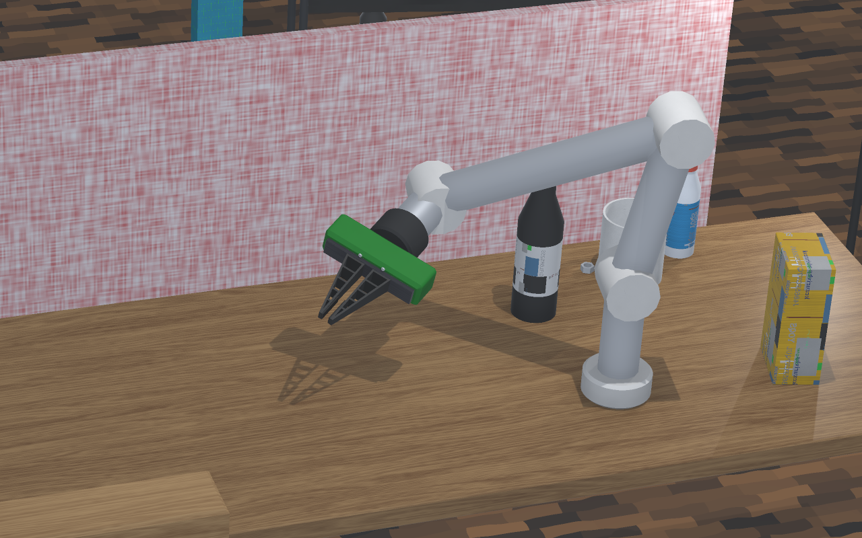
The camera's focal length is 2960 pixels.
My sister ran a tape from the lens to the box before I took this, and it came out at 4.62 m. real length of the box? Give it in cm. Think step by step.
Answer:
Depth ~ 462.0 cm (from the question)
Endpoints: (787, 384), (808, 233)
Apparent size = sqrt((808 - 787)**2 + (384 - 233)**2) = 152 px
Physical size = depth * apparent size / focal length = 462.0 * 152 / 2960 = 23.7 cm
